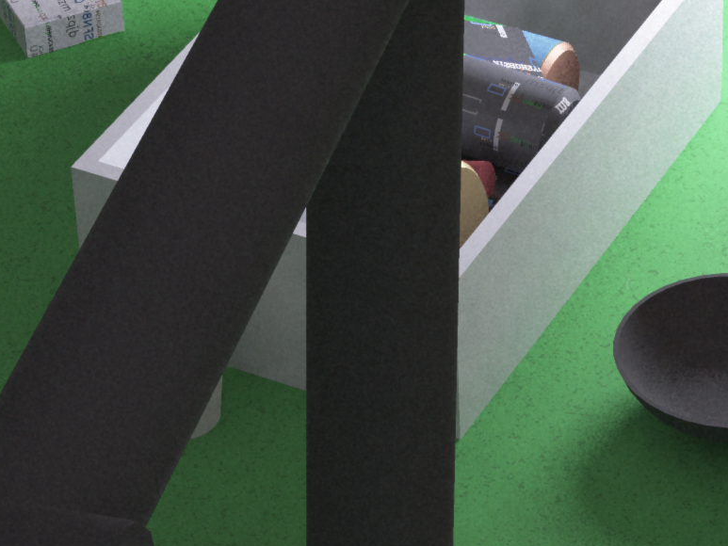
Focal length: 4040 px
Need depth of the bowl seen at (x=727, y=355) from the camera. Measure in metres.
Roughly 2.46 m.

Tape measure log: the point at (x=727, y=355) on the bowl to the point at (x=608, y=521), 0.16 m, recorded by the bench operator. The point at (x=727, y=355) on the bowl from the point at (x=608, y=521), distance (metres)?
From what you told me, 0.16 m.

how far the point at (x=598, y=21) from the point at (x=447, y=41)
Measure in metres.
0.92 m

